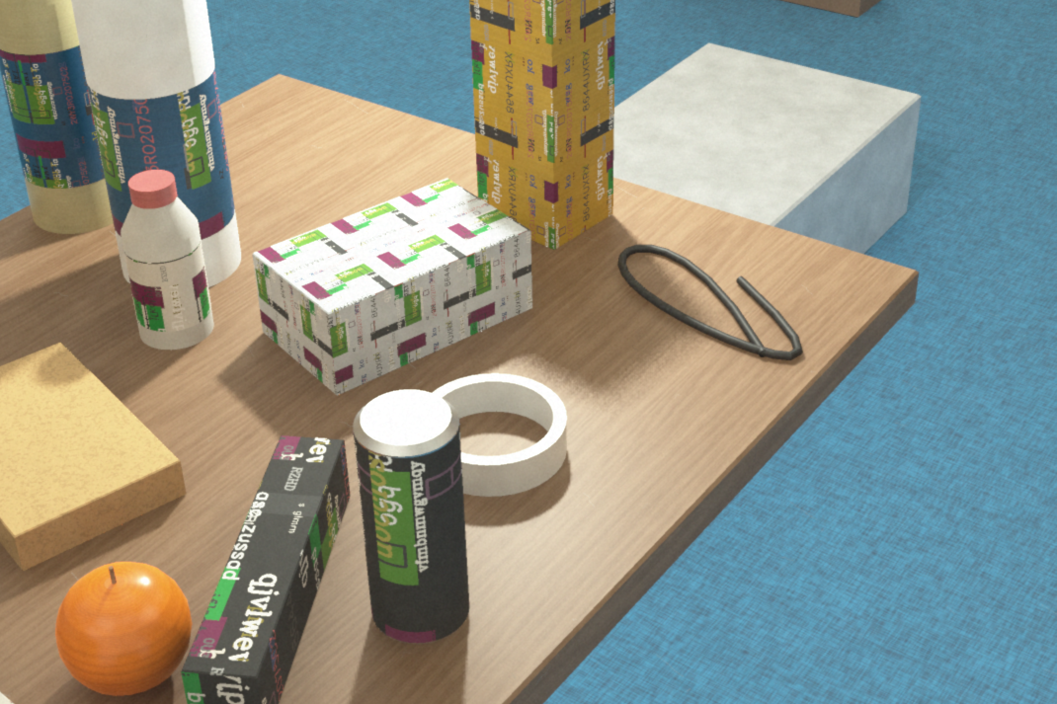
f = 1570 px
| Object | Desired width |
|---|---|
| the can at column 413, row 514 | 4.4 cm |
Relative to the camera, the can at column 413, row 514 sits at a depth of 78 cm.
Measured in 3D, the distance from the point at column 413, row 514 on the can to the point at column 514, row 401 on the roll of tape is 22.6 cm.
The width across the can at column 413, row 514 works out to 5.1 cm.
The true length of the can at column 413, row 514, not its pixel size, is 13.8 cm.
